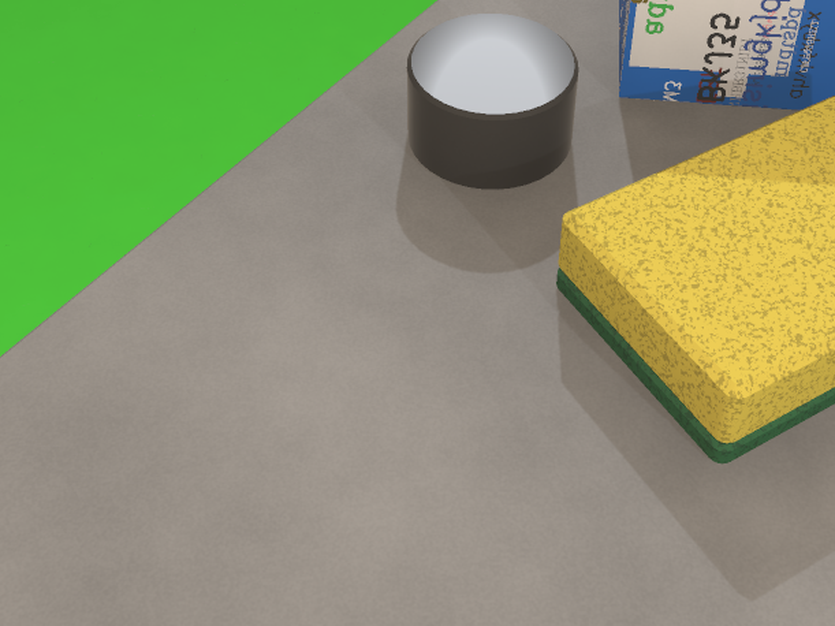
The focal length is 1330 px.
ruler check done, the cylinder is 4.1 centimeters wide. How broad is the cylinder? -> 4.1 centimeters
